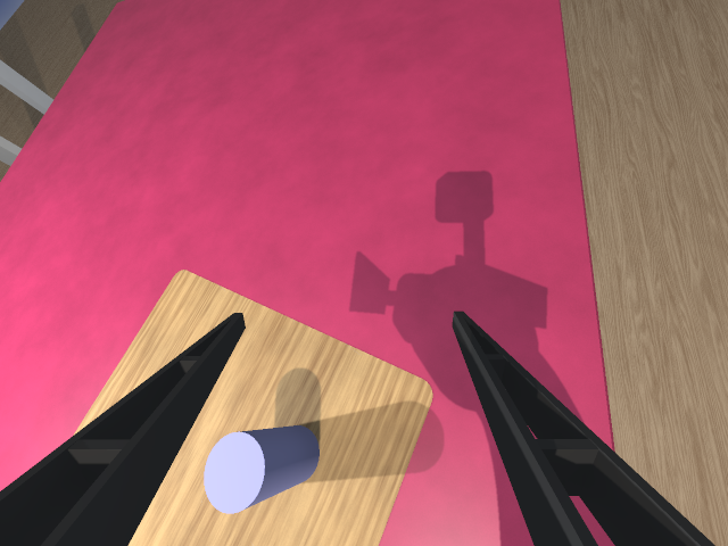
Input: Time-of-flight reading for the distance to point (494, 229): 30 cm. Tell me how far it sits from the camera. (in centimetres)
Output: 30
